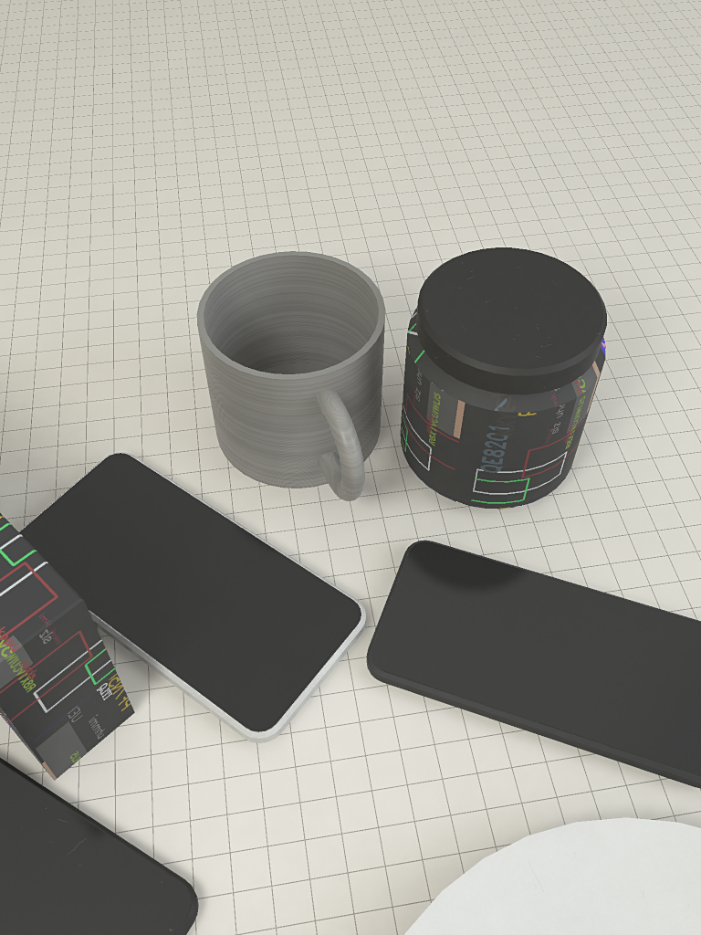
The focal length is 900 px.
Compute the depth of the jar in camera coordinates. approximately 36.1 cm
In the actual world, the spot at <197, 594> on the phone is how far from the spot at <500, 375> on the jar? approximately 16 cm
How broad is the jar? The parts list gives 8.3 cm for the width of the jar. 8.3 cm
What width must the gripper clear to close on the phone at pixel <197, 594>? approximately 7.6 cm
